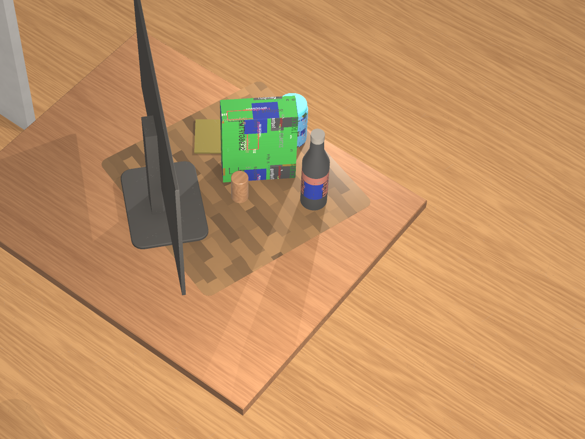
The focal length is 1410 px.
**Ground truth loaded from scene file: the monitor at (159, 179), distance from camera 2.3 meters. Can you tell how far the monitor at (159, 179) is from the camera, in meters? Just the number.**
2.3

